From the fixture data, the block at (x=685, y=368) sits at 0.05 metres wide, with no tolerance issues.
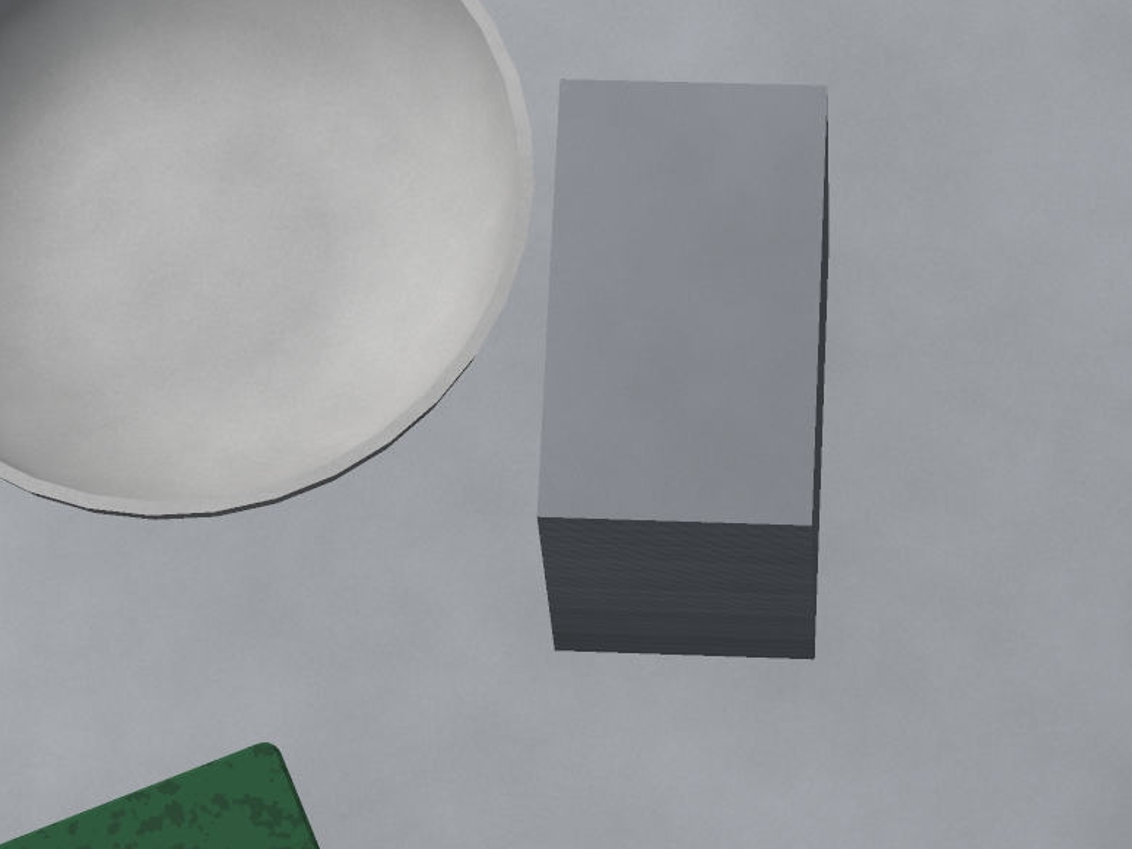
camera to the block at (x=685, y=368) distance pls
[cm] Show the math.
Actual span ≈ 5.0 cm (your figure)
Edge pixels: (545, 363), (824, 372)
Apparent span = sqrt((824 - 545)^2 + (372 - 363)^2) = 279 px
Focal length ≈ 6380 px
Distance from the camera = focal length * actual span / apparent span = 6380 * 5.0 / 279 = 114.3 cm
